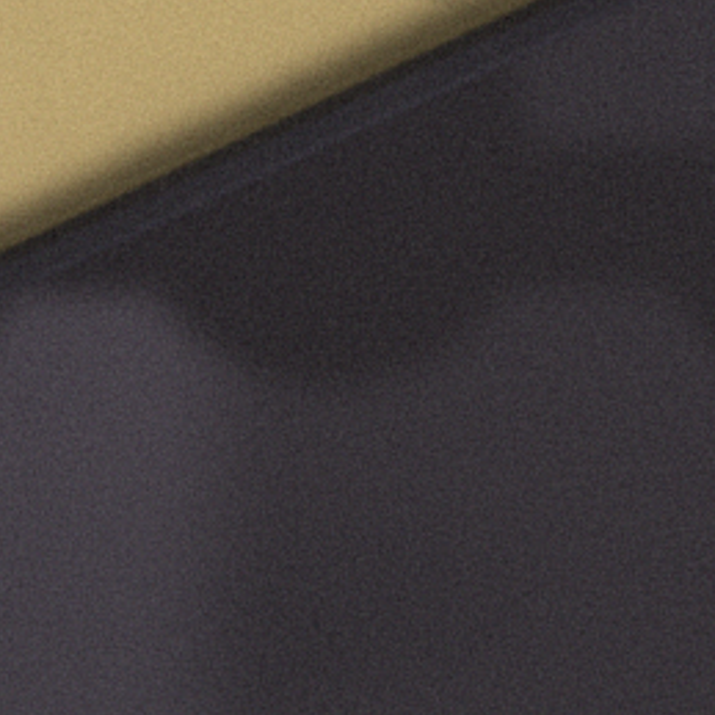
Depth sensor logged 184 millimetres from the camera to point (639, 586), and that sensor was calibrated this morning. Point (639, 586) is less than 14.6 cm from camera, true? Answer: No.
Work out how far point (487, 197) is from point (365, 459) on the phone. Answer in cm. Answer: 3.6 cm.
